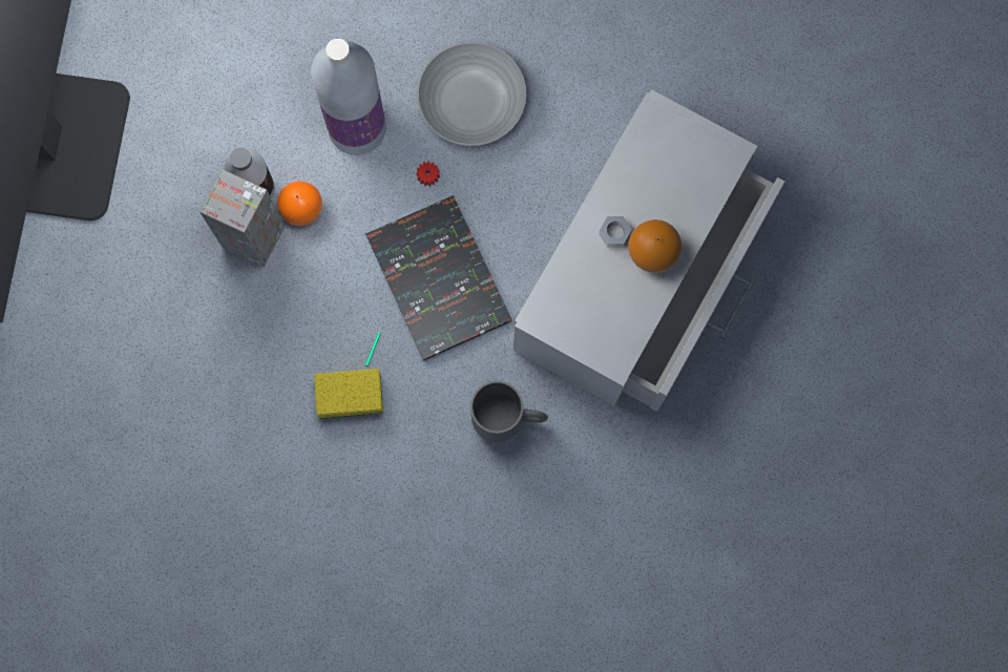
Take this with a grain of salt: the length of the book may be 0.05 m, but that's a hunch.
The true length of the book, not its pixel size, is 0.21 m.
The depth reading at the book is 2.35 m.
